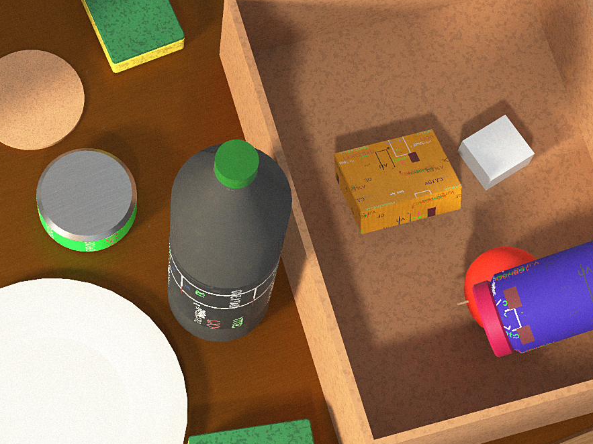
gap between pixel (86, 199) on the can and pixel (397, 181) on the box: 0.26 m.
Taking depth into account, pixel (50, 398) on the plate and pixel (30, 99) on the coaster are 0.27 m apart.
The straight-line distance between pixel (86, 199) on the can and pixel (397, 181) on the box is 0.26 m.
